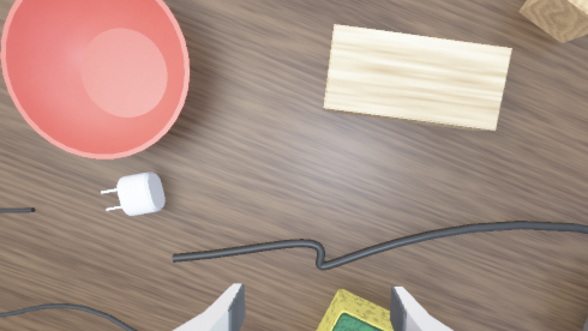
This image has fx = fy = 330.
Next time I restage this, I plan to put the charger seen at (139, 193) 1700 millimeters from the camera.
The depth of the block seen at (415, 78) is 197 millimeters.
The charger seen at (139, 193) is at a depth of 236 millimeters.
